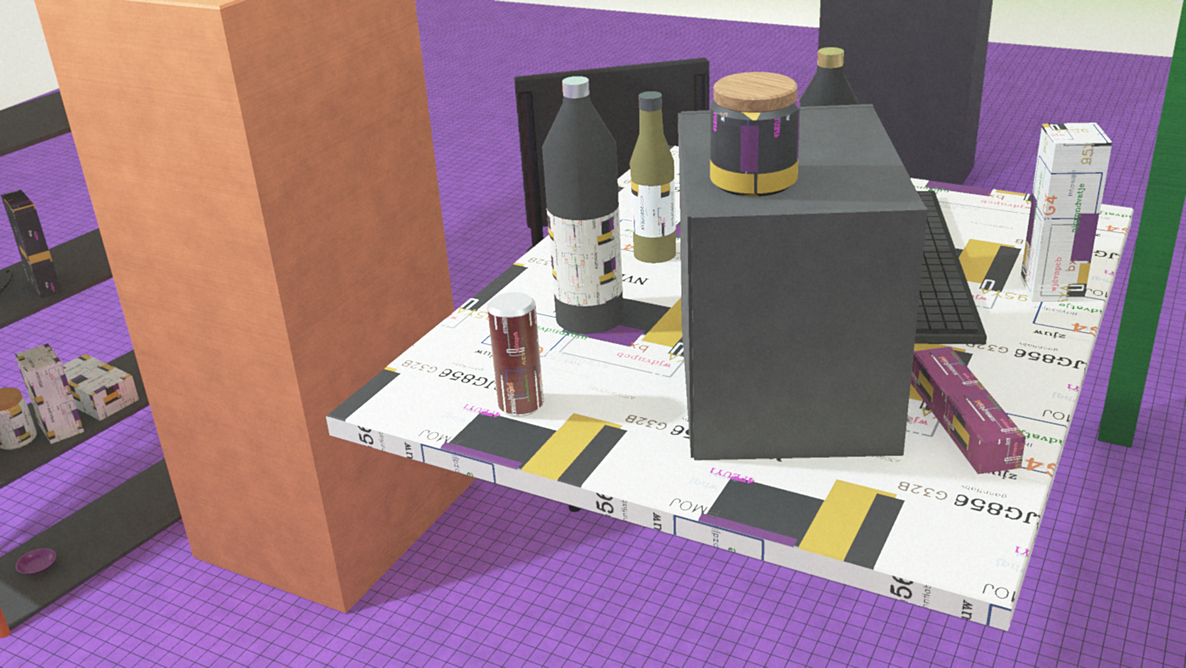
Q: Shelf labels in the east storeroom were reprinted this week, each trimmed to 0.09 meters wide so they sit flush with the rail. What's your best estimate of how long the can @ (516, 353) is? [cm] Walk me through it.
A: Depth ≈ 129.3 cm
Edges: (510, 292), (521, 416)
Size in the image = √((521 - 510)² + (416 - 292)²) = 124 px
Focal length ≈ 1180 px
Actual size = depth × size in the image / focal length = 129.3 × 124 / 1180 = 13.6 cm
